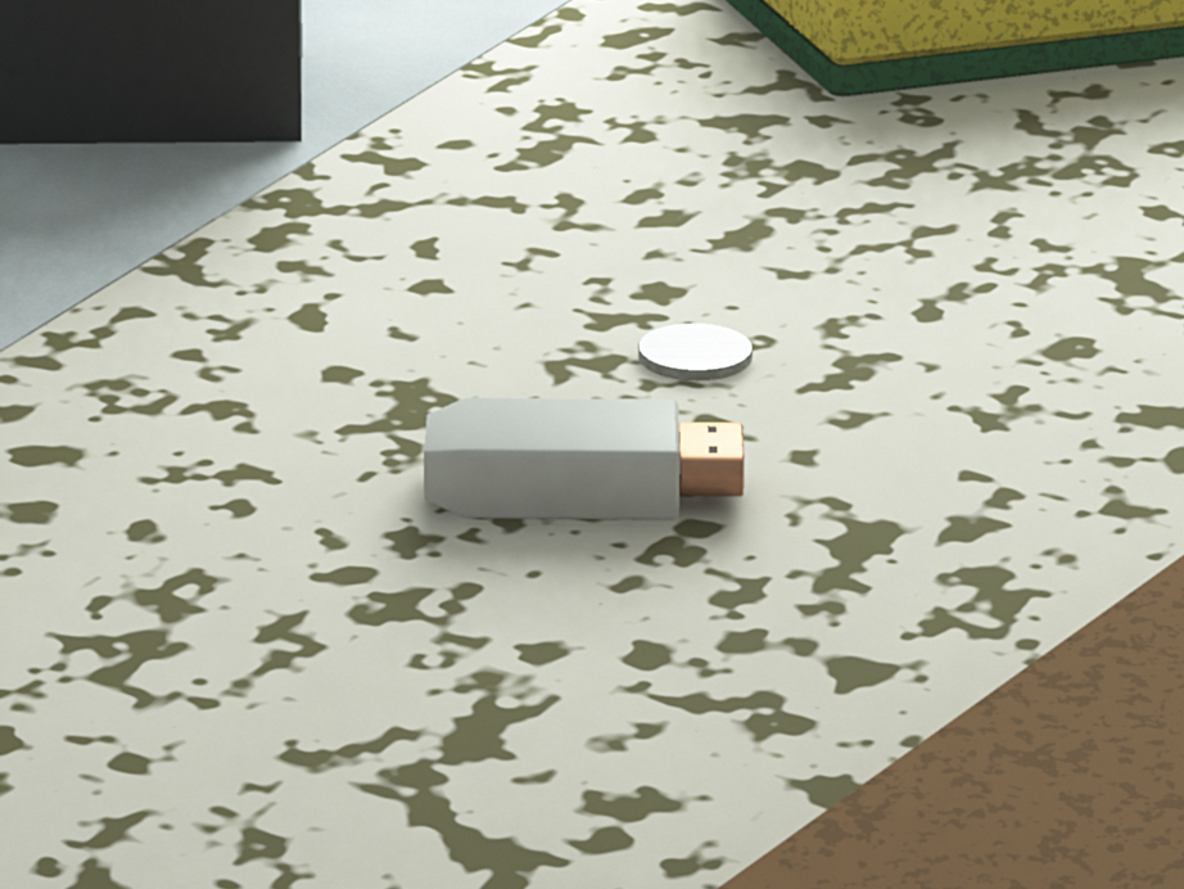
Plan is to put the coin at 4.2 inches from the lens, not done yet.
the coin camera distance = 30.1 inches
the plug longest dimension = 1.9 inches
